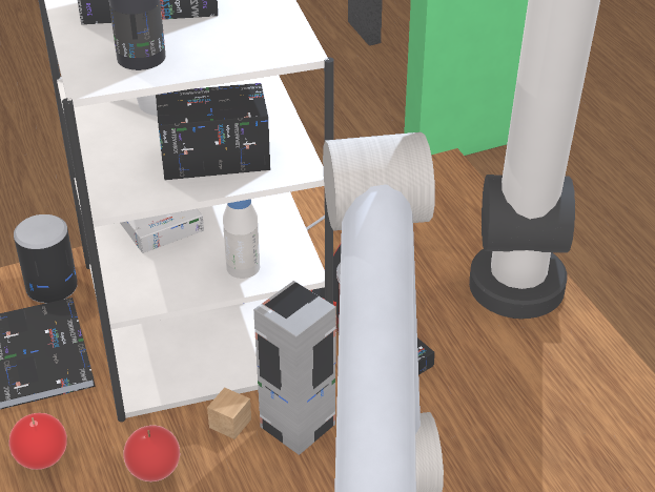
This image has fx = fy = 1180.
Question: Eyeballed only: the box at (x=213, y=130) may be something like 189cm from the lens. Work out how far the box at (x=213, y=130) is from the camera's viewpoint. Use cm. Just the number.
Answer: 133

